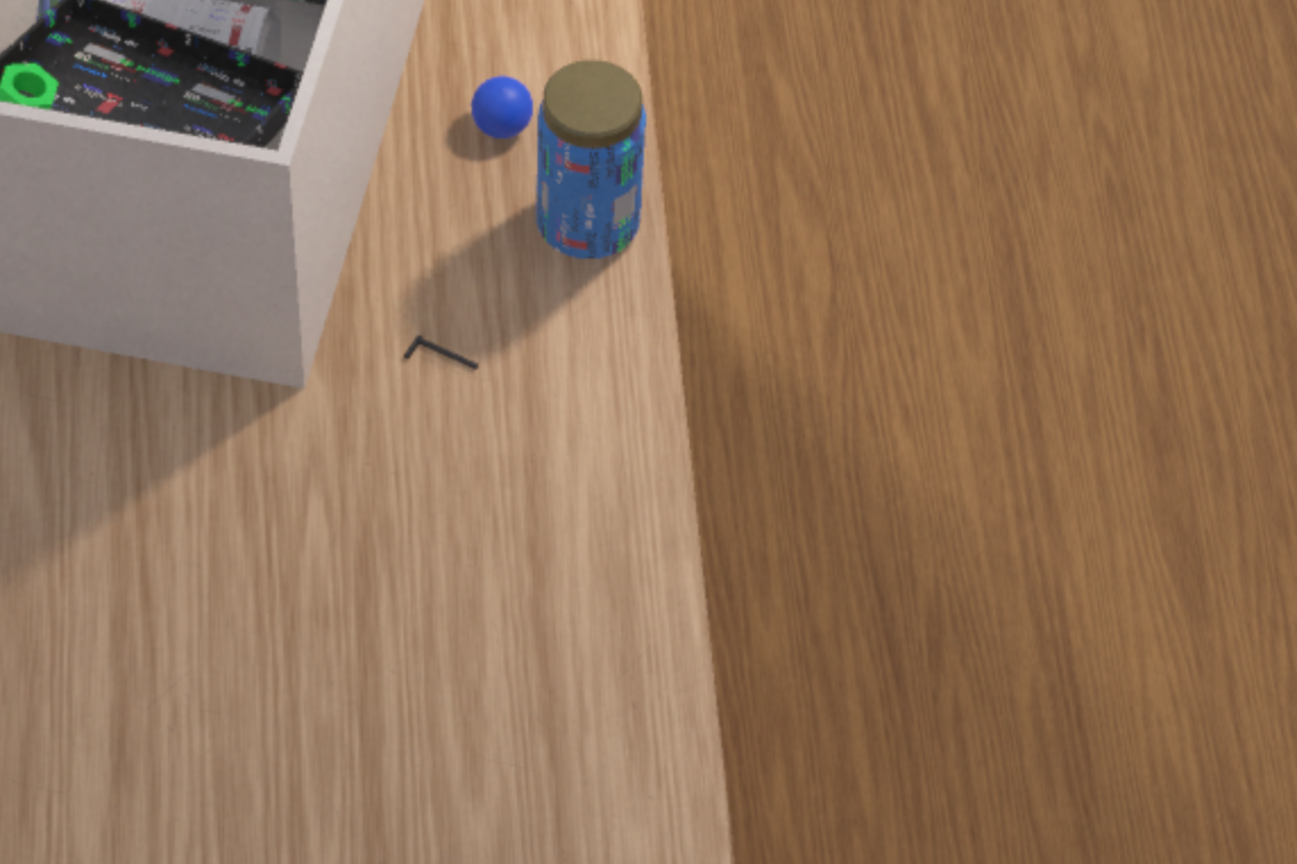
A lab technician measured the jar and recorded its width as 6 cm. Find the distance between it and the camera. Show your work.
Real span ≈ 6.0 cm (as stated)
Edge pixels: (537, 157), (641, 160)
Span in the image = √((641 − 537)² + (160 − 157)²) = 104 px
Focal length ≈ 3670 px
Depth = focal length × real span ÷ span in the image = 3670 × 6.0 ÷ 104 = 211.7 cm
